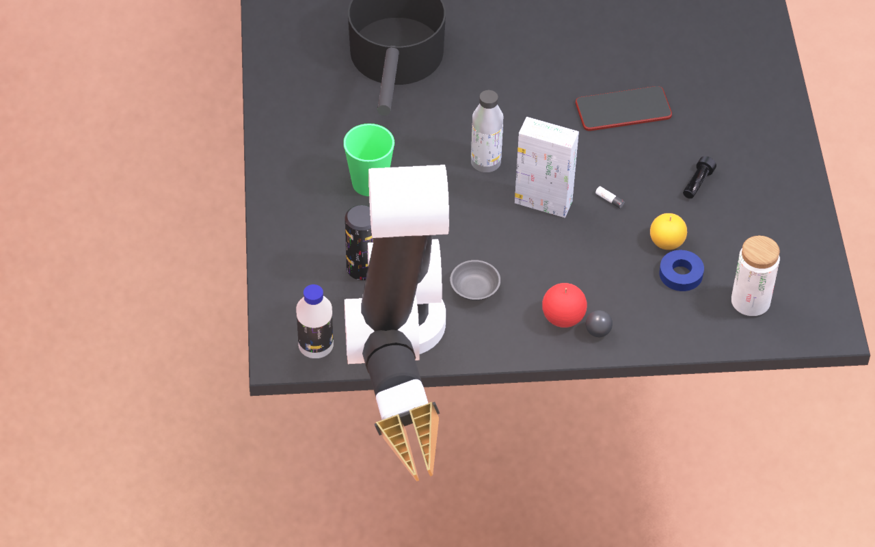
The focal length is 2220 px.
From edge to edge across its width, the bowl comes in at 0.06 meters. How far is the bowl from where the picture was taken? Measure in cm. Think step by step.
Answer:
Real span: about 6.0 cm, as given
Edge pixels: (450, 280), (500, 280)
Span in pixels = 500 - 450 = 50 px
Depth = focal length * real span / span in pixels = 2220 * 6.0 / 50 = 266.4 cm
